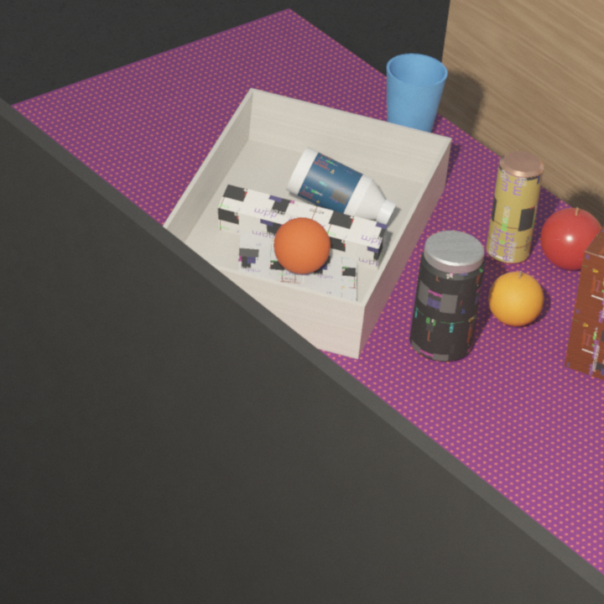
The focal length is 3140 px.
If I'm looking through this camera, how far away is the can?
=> It's 3.74m away.
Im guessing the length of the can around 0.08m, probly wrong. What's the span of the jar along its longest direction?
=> I'd say 0.15m.
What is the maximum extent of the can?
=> Approximately 0.14m.
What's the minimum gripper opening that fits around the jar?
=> roughly 0.07m
